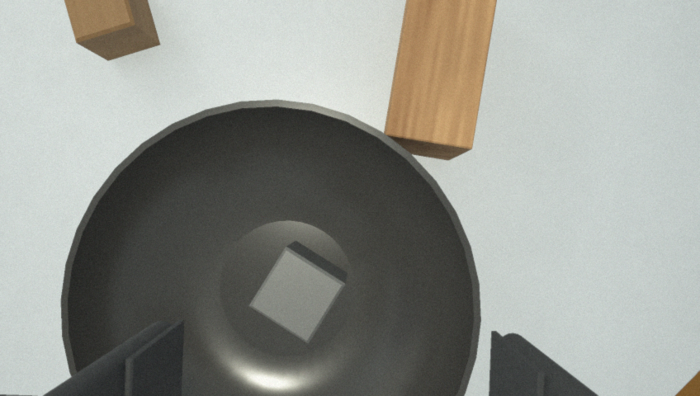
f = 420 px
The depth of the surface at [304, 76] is 23 cm.
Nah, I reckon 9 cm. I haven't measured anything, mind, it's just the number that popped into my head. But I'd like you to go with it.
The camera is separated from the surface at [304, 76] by 23 cm.
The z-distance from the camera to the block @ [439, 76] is 18 cm.
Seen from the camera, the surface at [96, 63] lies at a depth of 23 cm.
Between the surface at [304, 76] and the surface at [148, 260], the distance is 12 cm.
